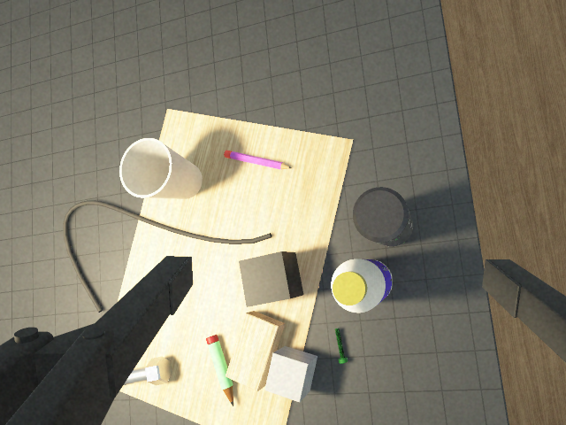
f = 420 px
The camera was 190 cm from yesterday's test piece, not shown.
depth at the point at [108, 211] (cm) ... 66.5
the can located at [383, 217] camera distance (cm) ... 39.4
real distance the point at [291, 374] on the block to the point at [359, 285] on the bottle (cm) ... 18.3
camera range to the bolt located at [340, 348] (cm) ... 51.8
